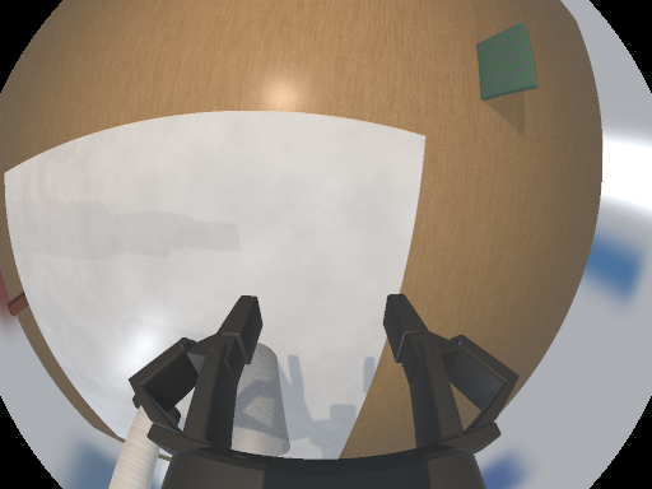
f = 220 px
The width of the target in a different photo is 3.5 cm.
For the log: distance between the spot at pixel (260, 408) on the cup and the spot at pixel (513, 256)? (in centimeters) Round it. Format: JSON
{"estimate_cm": 195}
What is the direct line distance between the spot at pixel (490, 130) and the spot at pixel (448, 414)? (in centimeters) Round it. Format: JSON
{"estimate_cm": 159}
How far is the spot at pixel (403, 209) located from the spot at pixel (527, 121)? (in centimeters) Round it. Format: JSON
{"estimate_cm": 190}
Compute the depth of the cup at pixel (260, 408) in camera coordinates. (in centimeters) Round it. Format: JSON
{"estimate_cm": 13}
